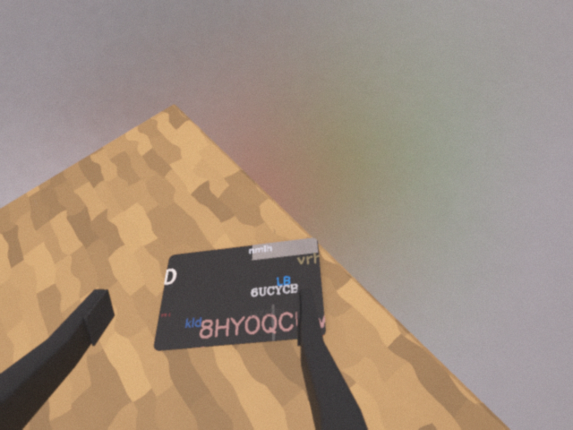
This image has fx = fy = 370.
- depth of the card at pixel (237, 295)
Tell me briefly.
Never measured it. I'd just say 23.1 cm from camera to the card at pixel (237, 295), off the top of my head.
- The distance between the lens and the card at pixel (237, 295) is 19.2 cm.
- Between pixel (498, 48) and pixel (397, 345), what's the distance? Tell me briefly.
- The direct distance between pixel (498, 48) and pixel (397, 345) works out to 148.2 cm.
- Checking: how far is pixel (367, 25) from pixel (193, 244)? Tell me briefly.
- Measured in 3D, the distance from pixel (367, 25) to pixel (193, 244) is 159.4 cm.
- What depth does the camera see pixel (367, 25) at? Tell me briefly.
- In camera coordinates, pixel (367, 25) has a depth of 154 cm.
